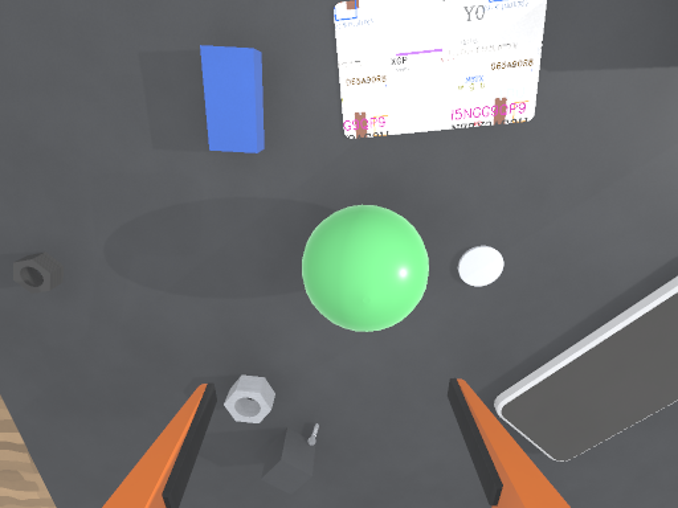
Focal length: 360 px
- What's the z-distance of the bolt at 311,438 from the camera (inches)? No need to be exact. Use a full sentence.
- Seen from the camera, the bolt at 311,438 lies at a depth of 10 inches.
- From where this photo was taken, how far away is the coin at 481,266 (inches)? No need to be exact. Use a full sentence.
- The depth of the coin at 481,266 is 8 inches.
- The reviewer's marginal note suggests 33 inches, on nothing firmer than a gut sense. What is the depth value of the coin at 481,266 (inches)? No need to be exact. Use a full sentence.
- The z-distance from the camera to the coin at 481,266 is 8 inches.
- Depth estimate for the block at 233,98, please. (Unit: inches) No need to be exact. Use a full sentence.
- The block at 233,98 is at a depth of 6 inches.
